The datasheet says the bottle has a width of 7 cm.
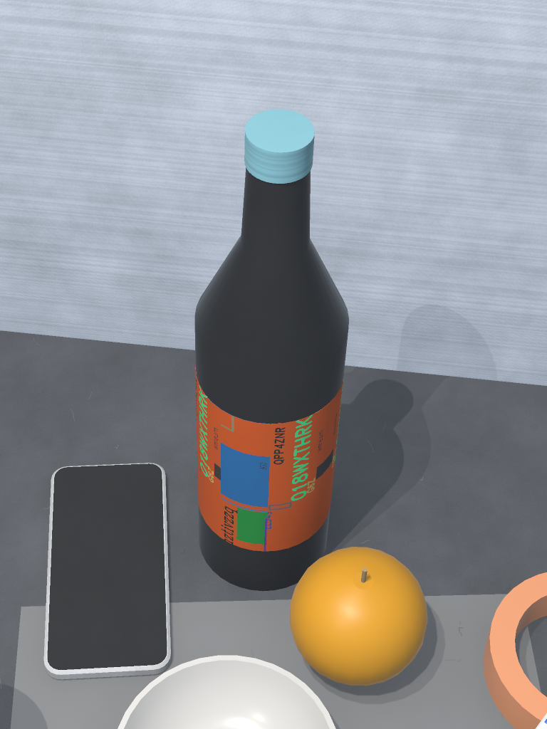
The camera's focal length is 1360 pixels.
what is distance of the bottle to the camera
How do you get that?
Physical span ≈ 7.0 cm (your figure)
Opposite edges: (195, 349), (345, 349)
Span in the image = 345 - 195 = 150 px
Depth = focal length * physical span / span in the image = 1360 * 7.0 / 150 = 63.5 cm
